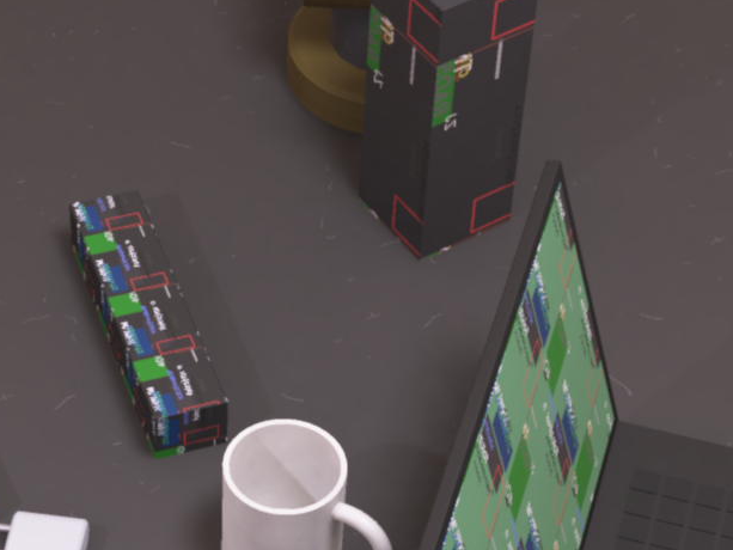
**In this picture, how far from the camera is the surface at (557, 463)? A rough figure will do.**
Approximately 1.4m

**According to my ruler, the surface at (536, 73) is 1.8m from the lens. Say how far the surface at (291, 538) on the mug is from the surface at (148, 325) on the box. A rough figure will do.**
Approximately 0.2m

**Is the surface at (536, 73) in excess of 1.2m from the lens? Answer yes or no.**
Yes

